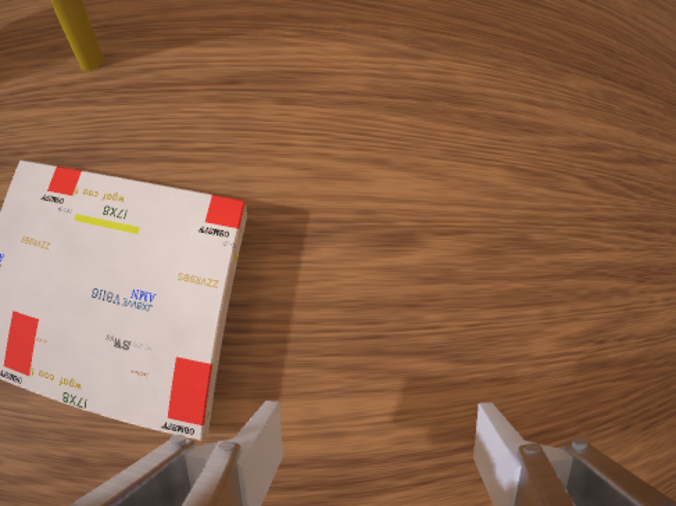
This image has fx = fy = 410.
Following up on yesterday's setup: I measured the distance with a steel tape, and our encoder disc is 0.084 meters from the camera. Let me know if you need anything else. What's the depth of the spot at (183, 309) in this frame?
0.166 meters

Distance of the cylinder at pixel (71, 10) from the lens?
0.161 meters

